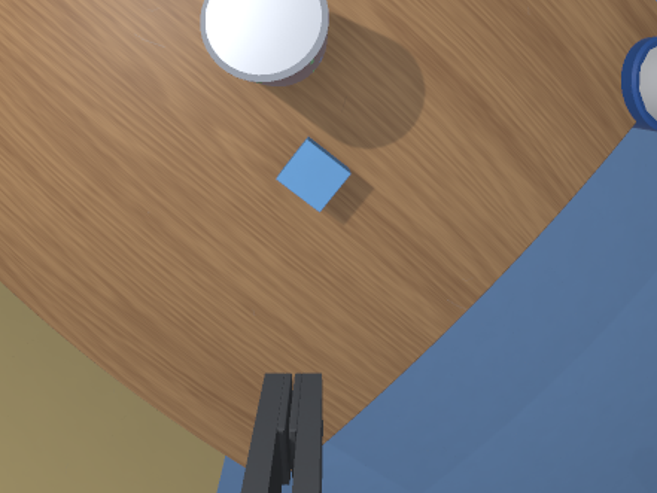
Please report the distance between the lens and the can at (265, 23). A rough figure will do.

About 25 cm

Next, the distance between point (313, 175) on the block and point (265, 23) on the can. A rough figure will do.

About 13 cm

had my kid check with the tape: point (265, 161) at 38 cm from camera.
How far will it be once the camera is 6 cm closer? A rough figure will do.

32 cm

